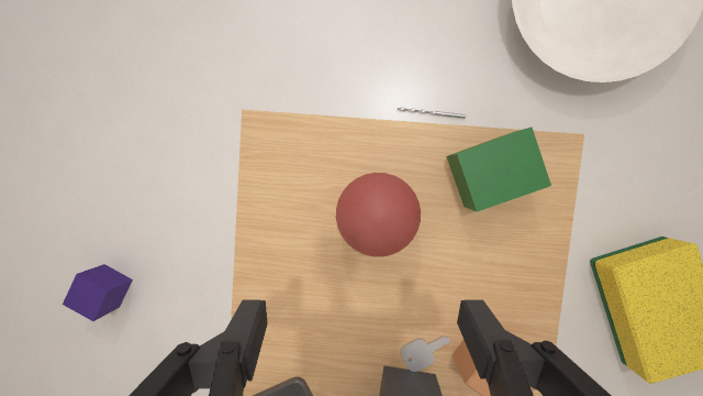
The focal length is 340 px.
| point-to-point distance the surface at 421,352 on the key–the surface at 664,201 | 24.5 cm |
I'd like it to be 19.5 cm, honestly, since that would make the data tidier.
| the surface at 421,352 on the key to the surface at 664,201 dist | 24.5 cm |
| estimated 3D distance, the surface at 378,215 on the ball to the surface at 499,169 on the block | 10.2 cm |
